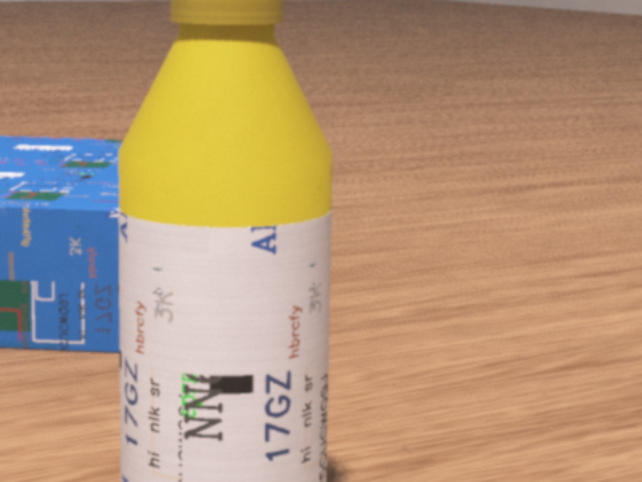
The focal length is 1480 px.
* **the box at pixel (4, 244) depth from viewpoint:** 23.4 in.
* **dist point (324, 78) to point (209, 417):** 56 in.
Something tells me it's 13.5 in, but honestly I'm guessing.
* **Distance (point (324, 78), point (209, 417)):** 56 in.
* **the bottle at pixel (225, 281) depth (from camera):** 15 in.
